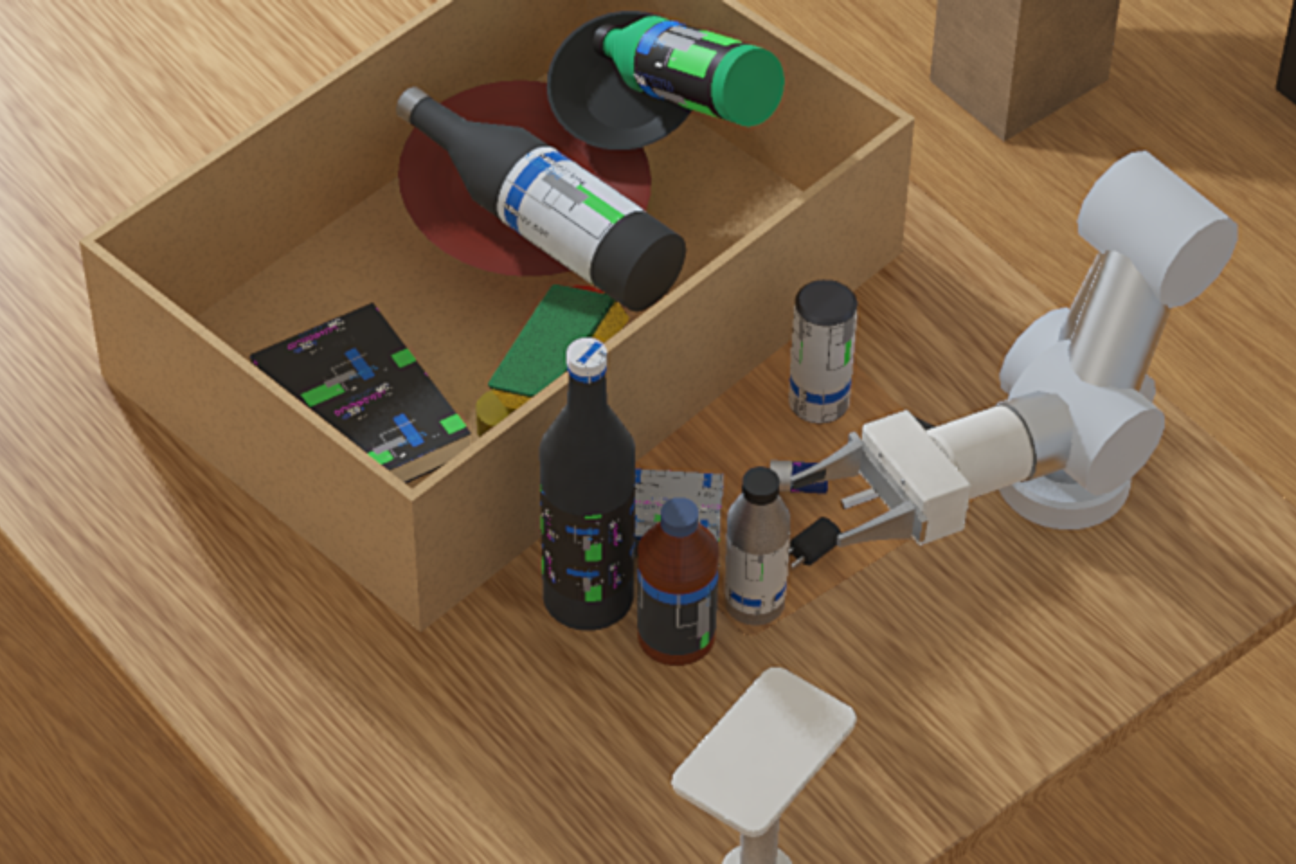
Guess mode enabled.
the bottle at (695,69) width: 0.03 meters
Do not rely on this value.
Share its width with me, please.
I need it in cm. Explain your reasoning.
Depth ~ 298.5 cm
Opposite edges: (676, 103), (699, 29)
Size in pixels = sqrt((699 - 676)**2 + (103 - 29)**2) = 77 px
Focal length ~ 3460 px
Real size = depth * size in pixels / focal length = 298.5 * 77 / 3460 = 6.6 cm
